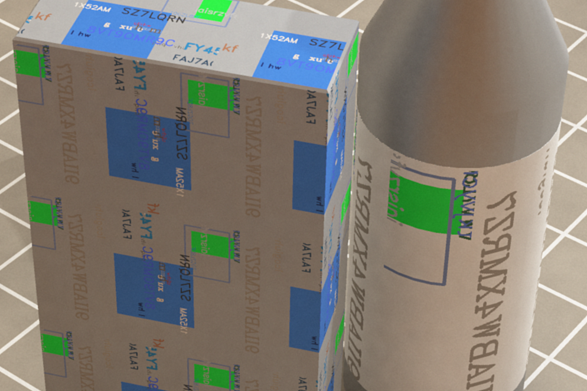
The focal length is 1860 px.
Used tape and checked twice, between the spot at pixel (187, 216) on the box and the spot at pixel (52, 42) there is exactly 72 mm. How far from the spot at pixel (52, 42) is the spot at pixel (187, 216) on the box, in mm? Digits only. 72
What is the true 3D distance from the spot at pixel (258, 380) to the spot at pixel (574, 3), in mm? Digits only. 374
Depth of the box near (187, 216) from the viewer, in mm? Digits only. 593
